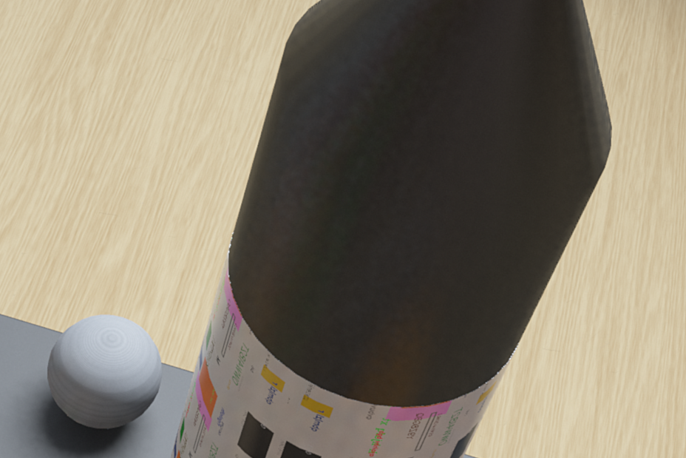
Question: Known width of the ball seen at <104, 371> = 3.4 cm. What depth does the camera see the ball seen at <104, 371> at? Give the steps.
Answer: Physical size = 3.4 cm (given)
Edge pixels: (64, 411), (145, 331)
Size in pixels = √((145 - 64)² + (411 - 331)²) = 114 px
Focal length ≈ 1880 px
Depth = focal length × physical size / size in pixels = 1880 × 3.4 / 114 = 56.1 cm
